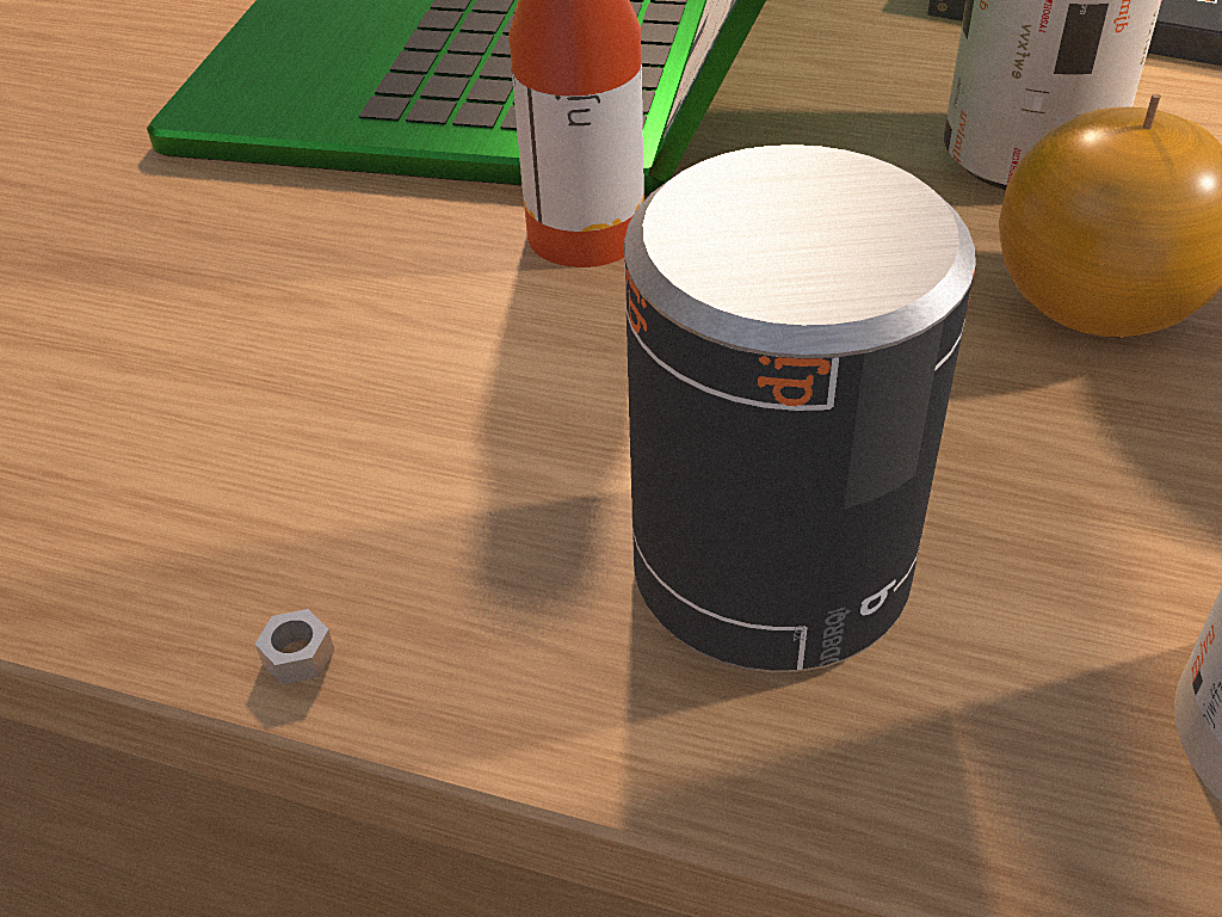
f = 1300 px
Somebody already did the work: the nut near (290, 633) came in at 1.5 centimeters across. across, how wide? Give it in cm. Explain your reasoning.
Real span = 1.5 cm (given)
No estimate is needed, so the answer is 1.5 cm.
